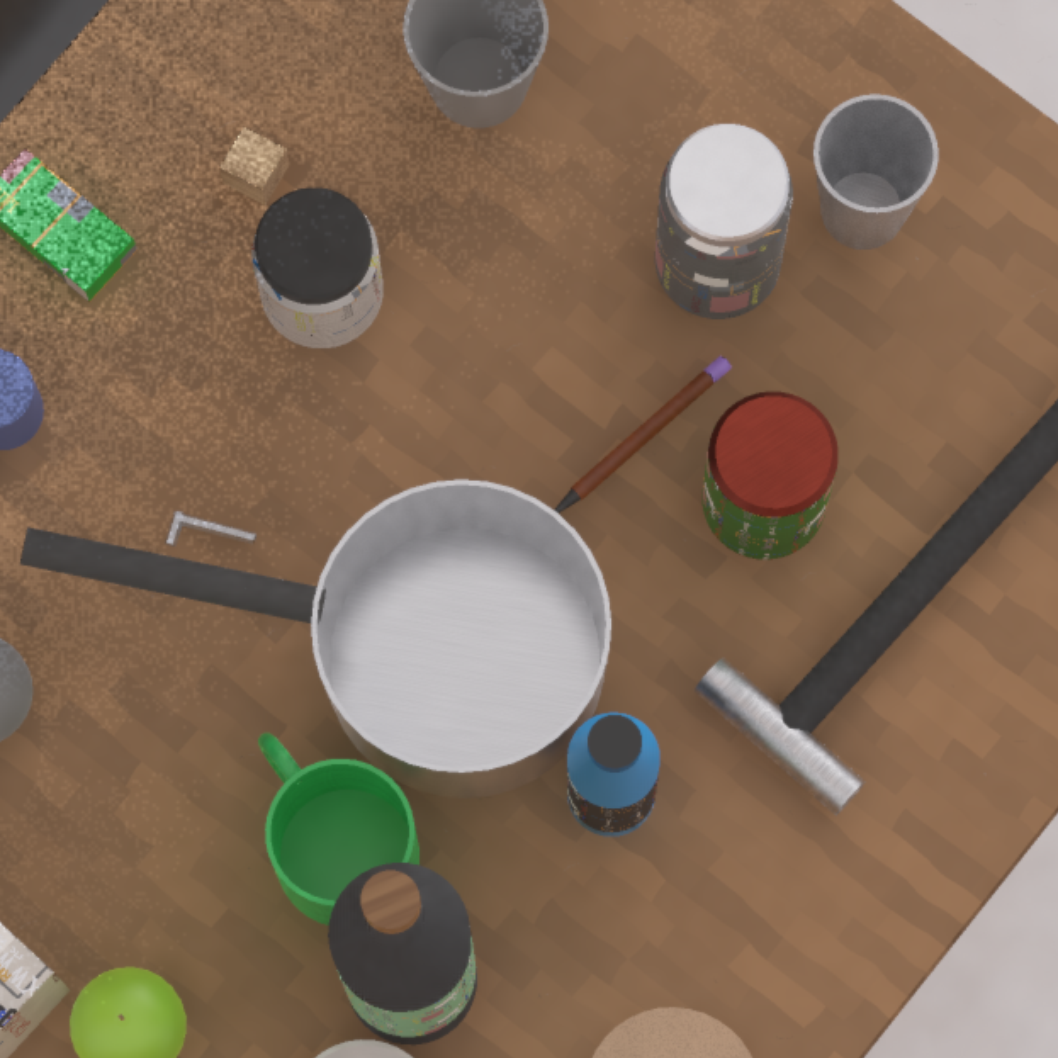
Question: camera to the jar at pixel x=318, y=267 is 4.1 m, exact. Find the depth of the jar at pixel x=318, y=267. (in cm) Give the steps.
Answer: Distance ≈ 410.0 cm (your figure)
So the depth is 410.0 cm.
